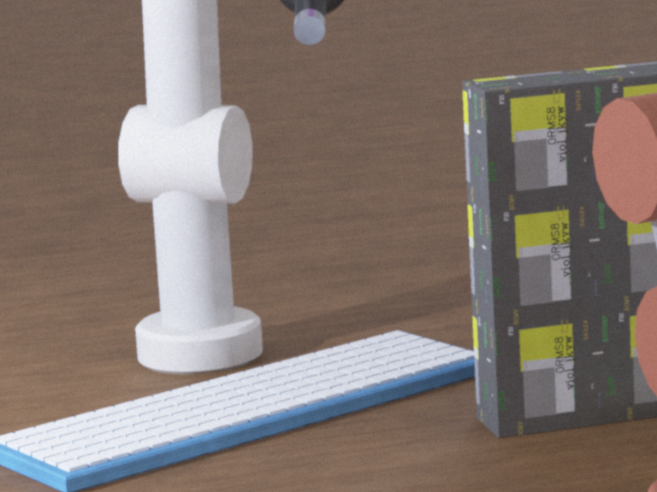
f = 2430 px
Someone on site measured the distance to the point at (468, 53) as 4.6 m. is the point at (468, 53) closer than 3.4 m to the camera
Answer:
No
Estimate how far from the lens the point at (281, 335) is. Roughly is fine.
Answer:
The depth is 2.7 m.
